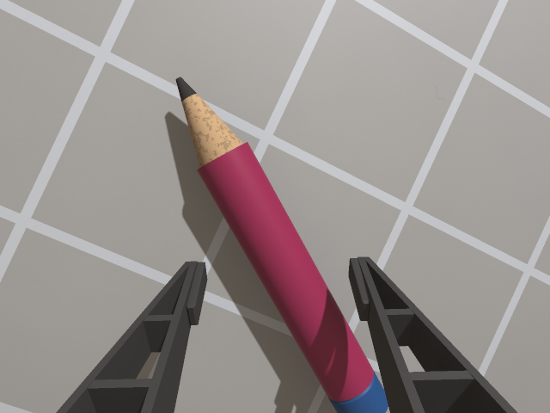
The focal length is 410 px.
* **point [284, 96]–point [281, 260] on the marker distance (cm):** 5.3
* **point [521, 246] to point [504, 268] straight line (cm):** 1
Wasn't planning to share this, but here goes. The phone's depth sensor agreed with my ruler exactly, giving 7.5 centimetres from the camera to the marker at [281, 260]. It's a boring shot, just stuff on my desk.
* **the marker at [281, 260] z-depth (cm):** 7.5
